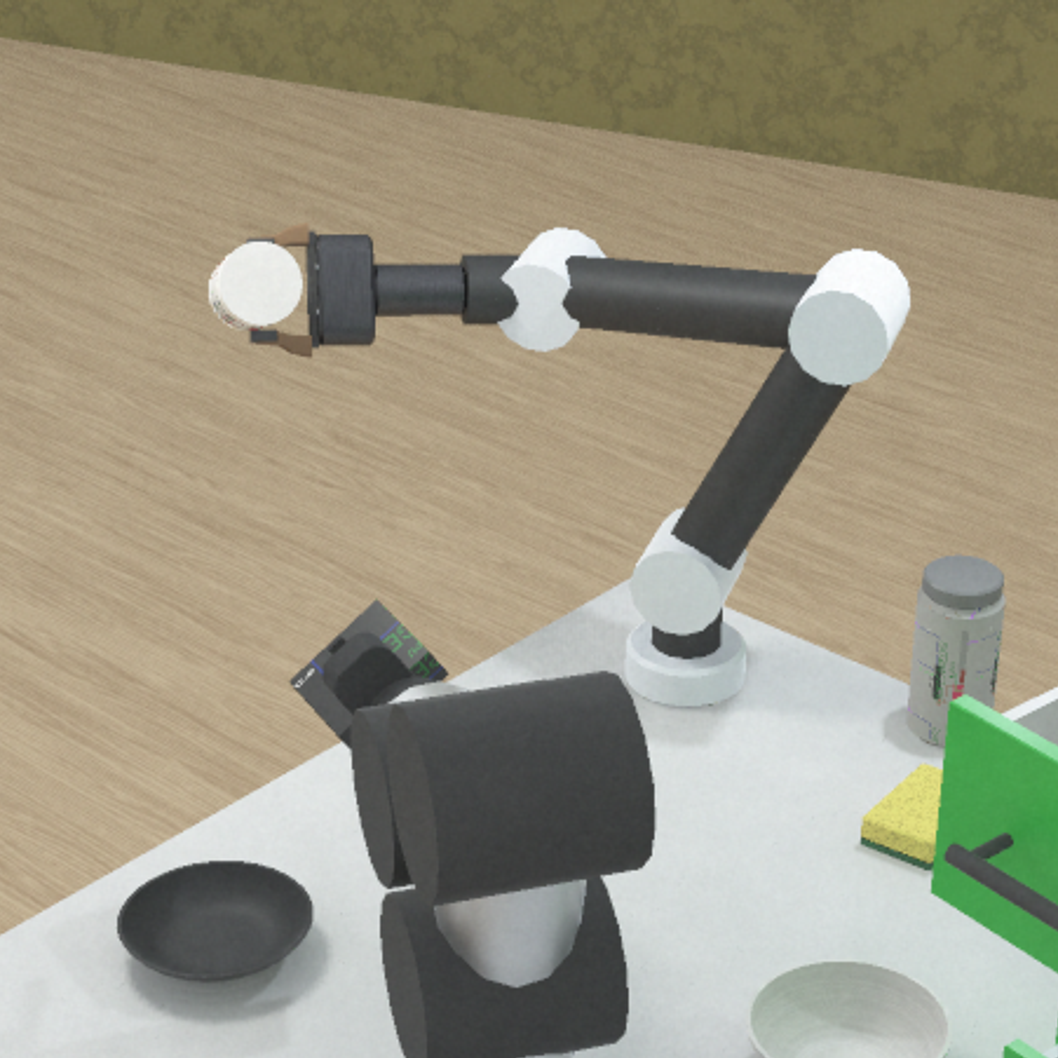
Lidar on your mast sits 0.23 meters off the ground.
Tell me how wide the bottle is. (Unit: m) roughly 0.07 meters
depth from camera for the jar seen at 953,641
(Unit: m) roughly 1.94 meters
